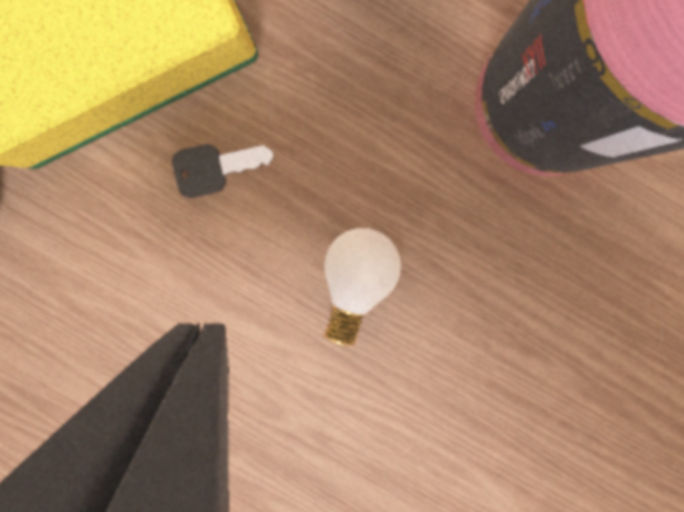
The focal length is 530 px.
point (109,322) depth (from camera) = 24 centimeters
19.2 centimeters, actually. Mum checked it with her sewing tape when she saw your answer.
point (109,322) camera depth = 19.2 centimeters
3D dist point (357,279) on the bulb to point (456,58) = 8.1 centimeters
